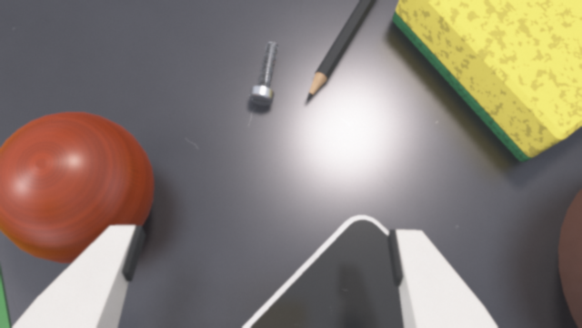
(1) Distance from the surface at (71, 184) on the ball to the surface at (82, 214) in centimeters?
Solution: 1 centimeter.
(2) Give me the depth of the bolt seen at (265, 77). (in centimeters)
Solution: 21.4 centimeters.
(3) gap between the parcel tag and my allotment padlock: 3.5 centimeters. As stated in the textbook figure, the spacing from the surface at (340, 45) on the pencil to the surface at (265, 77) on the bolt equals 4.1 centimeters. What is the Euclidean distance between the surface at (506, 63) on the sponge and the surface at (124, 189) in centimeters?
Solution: 16.1 centimeters.
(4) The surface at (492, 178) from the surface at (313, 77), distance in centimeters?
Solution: 9.6 centimeters.
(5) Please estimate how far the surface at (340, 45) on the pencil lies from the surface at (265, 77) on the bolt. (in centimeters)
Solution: 4.1 centimeters.
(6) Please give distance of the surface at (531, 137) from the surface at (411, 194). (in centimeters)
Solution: 5.6 centimeters.
